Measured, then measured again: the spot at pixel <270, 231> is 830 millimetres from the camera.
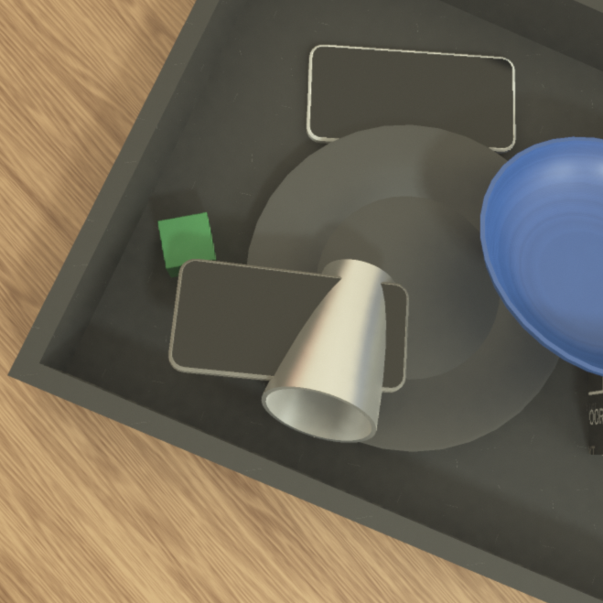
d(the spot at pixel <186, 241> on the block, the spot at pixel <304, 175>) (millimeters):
131
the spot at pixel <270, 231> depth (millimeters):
830
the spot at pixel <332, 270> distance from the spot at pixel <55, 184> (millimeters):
286
